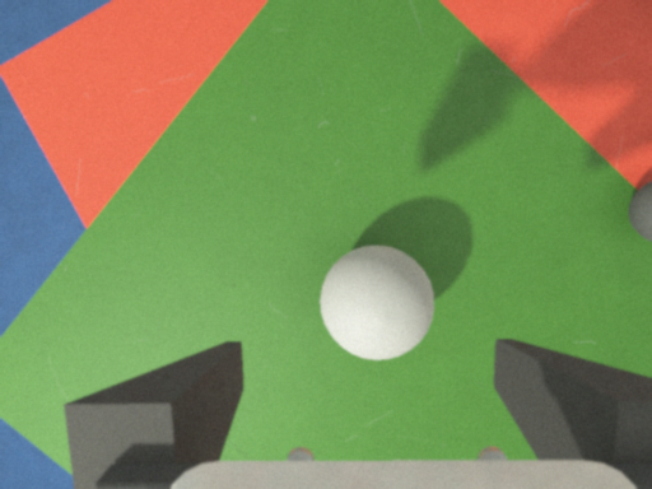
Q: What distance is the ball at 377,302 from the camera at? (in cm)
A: It's roughly 18.1 centimeters from the lens.
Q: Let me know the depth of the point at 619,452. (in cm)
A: About 7.1 centimeters.
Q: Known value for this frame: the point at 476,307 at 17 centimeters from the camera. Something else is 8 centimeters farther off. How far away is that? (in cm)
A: That comes to 25 centimeters.
